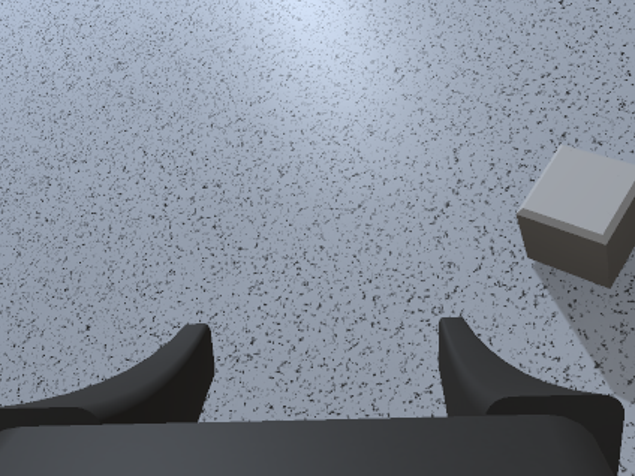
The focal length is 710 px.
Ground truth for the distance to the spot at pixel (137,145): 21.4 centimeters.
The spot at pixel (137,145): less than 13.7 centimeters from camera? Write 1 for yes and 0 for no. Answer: 0
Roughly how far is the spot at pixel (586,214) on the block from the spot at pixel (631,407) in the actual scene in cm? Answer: 3.5
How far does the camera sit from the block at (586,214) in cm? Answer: 12.4
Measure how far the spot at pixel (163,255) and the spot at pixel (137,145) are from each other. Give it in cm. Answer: 4.5
